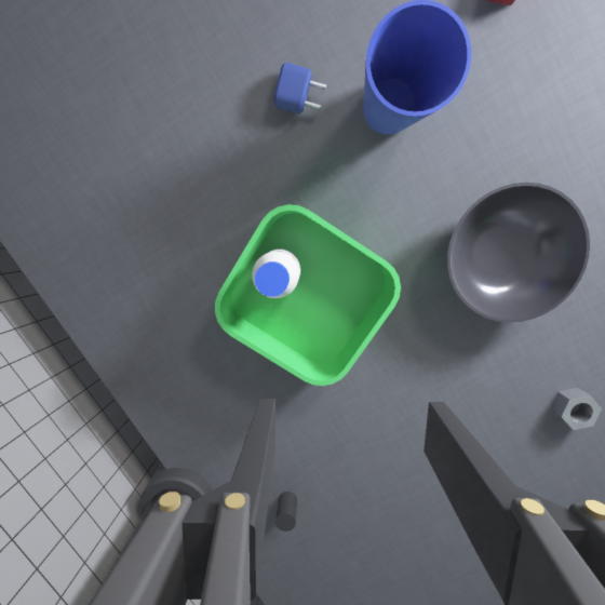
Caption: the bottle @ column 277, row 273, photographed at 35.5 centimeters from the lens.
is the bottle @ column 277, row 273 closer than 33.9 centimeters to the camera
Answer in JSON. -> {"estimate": false}
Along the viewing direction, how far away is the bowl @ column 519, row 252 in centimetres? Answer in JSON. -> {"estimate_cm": 44}
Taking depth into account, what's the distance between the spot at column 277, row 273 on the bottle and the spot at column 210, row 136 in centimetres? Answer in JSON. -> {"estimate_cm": 20.1}
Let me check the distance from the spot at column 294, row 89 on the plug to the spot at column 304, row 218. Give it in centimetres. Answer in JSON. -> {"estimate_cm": 13.8}
